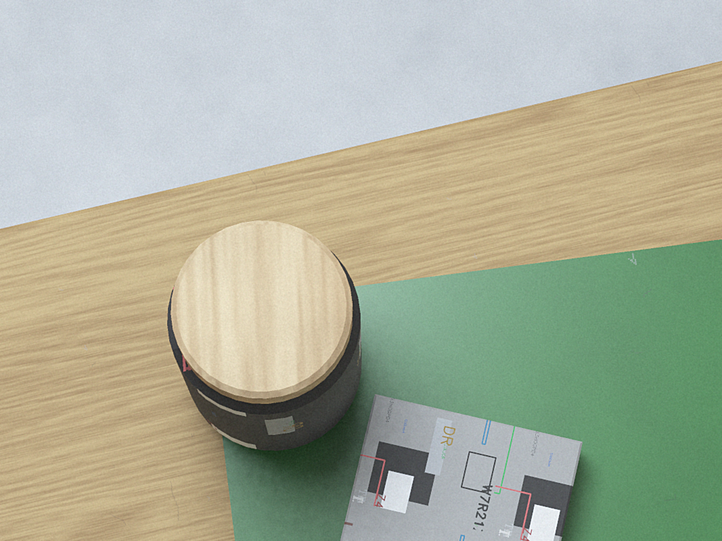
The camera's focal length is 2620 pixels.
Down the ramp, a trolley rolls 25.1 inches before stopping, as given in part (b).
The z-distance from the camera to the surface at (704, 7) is 65.6 inches.
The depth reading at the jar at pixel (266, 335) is 34.3 inches.
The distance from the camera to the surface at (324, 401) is 35.6 inches.
